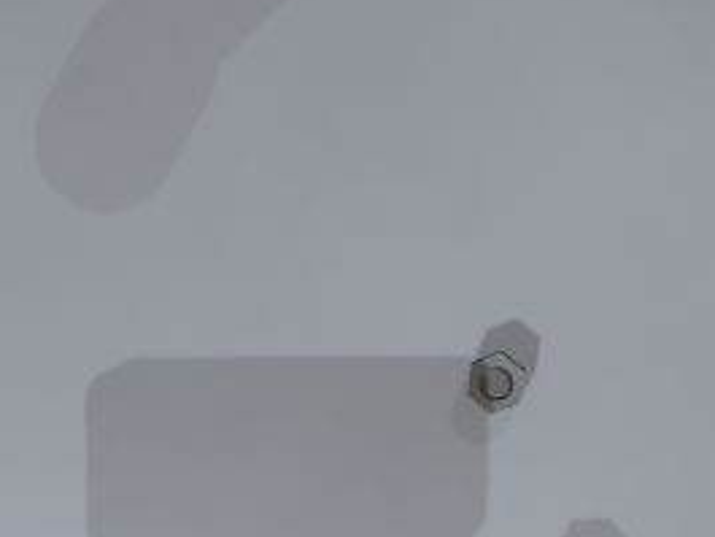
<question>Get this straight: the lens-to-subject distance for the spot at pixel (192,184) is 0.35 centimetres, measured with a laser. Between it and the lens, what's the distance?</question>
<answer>0.35 centimetres can't be right. It looks like about 23.8 centimetres.</answer>
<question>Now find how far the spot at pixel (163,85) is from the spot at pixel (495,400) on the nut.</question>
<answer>11.1 centimetres</answer>
